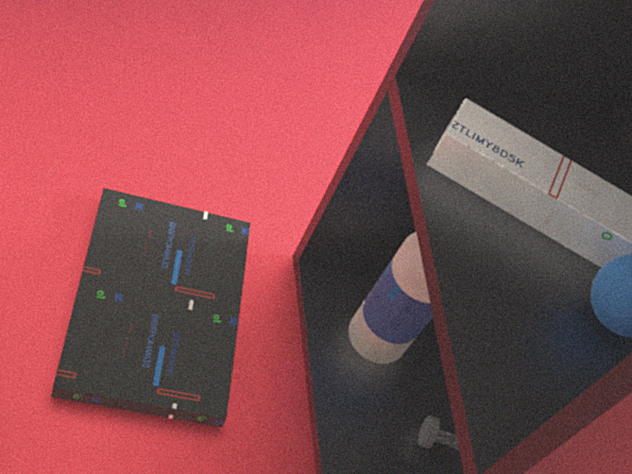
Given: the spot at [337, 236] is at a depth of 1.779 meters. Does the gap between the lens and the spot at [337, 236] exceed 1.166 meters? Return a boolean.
True

